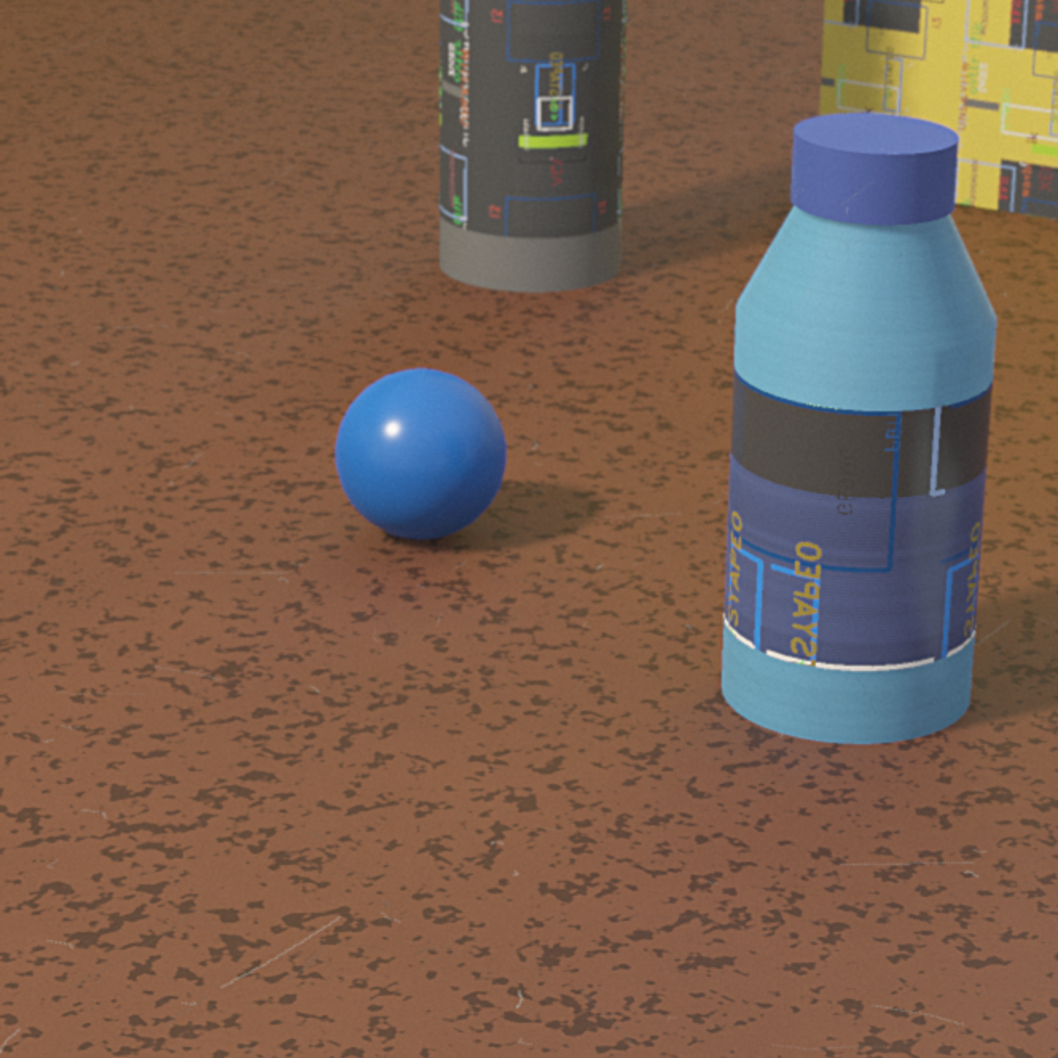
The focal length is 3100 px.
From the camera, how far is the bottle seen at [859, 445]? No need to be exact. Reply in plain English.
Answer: That's 0.56 m.
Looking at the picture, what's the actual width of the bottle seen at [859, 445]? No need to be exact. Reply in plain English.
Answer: 0.05 m
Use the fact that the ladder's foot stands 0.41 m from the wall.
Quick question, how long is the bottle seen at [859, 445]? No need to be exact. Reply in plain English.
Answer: I'd say 0.12 m.
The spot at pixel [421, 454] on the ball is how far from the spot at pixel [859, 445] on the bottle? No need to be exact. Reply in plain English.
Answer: roughly 0.12 m
